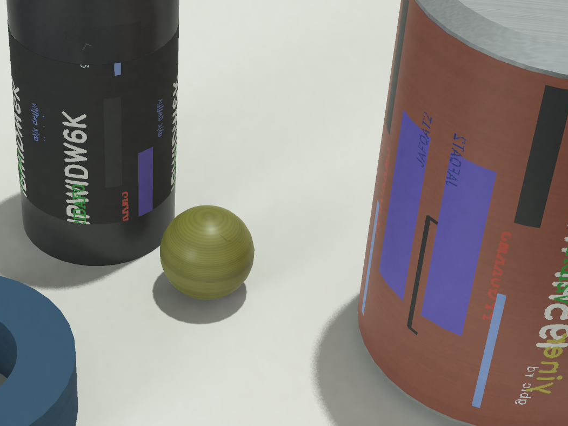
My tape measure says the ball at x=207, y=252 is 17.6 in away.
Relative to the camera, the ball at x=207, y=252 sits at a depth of 17.6 in.
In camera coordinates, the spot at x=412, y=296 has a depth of 16.1 in.
